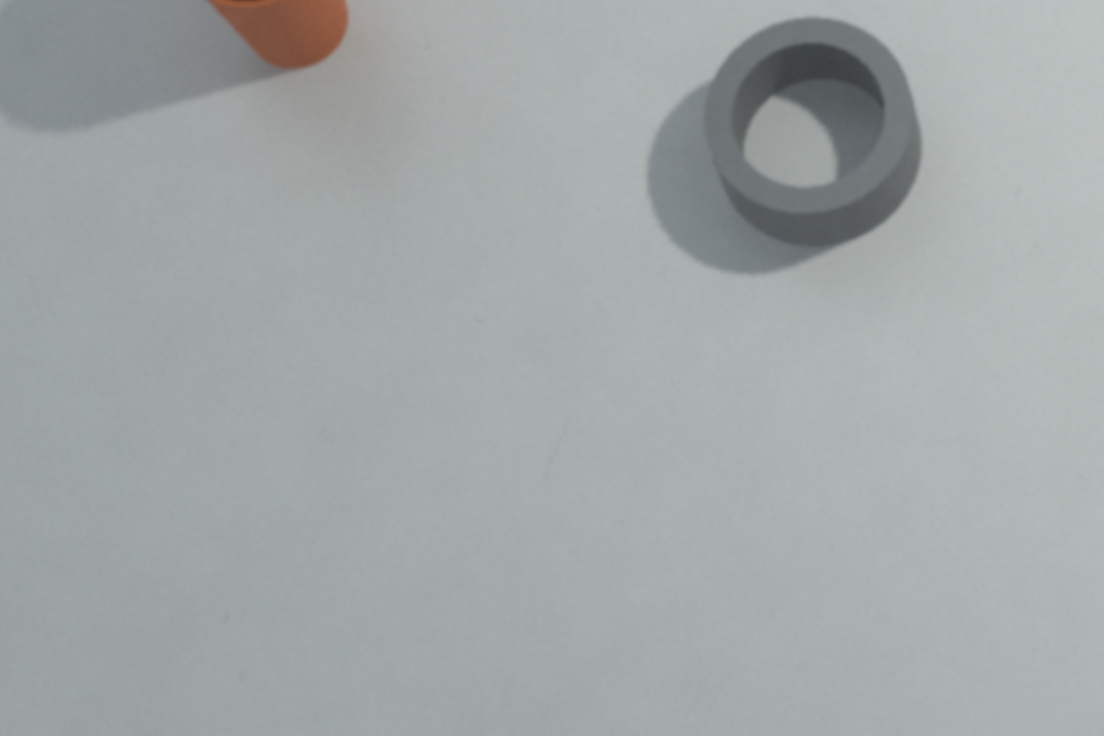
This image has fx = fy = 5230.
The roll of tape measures 10 cm across.
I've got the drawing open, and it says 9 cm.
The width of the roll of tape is 9 cm.
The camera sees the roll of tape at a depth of 235 cm.
